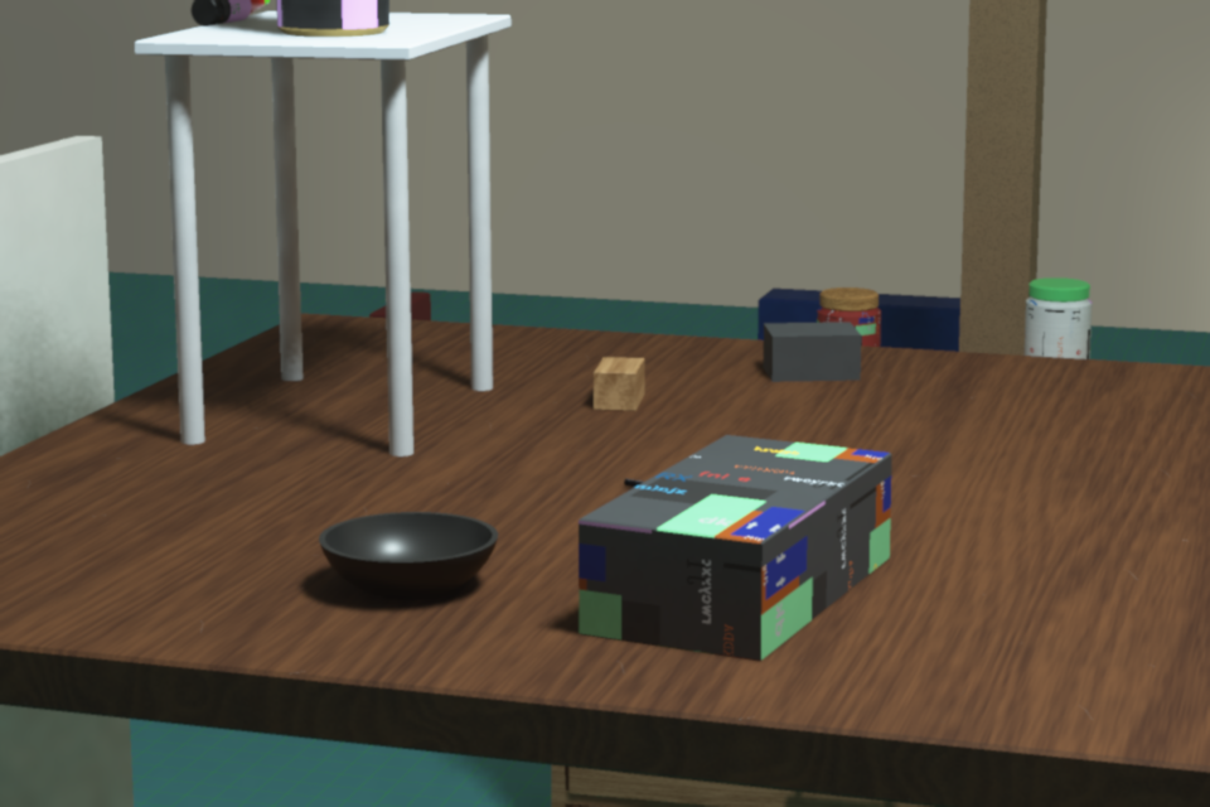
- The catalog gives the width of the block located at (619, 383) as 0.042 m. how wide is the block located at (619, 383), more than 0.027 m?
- yep
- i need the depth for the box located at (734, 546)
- 1.524 m.
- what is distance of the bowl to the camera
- Depth: 1.72 m.
